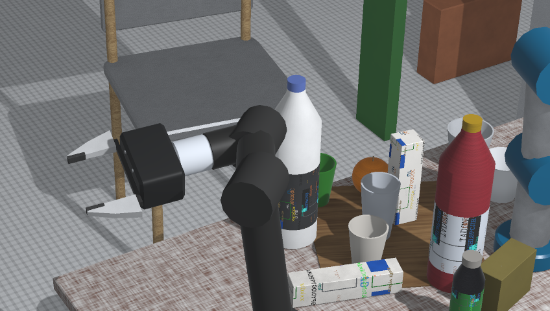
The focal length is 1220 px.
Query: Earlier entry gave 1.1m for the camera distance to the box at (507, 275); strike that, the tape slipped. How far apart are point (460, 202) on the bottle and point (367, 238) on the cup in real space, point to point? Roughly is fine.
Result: About 0.2m
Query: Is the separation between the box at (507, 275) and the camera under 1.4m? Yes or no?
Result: No
